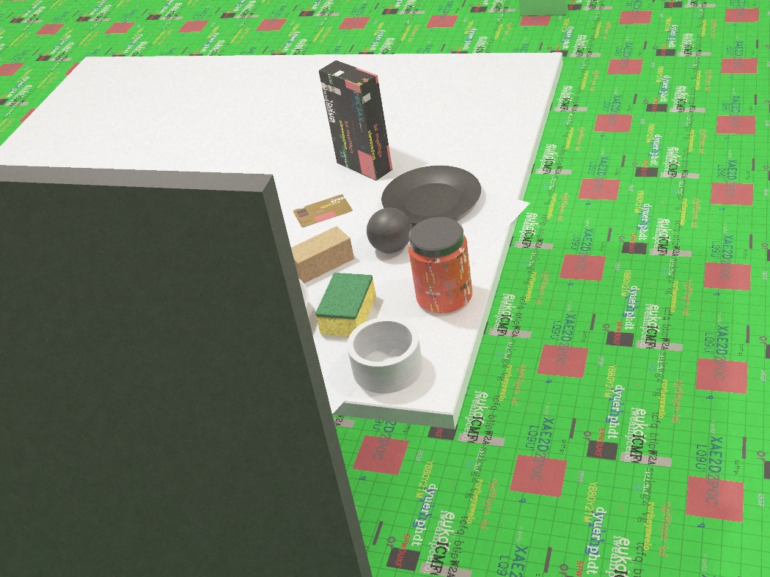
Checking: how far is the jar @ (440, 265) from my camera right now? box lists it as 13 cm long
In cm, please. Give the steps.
Real span = 13.0 cm (from the question)
Opposite edges: (434, 218), (445, 312)
Span in the image = sqrt((445 - 434)**2 + (312 - 218)**2) = 95 px
Focal length ~ 1040 px
Distance from the camera = focal length * real span / span in the image = 1040 * 13.0 / 95 = 142.3 cm
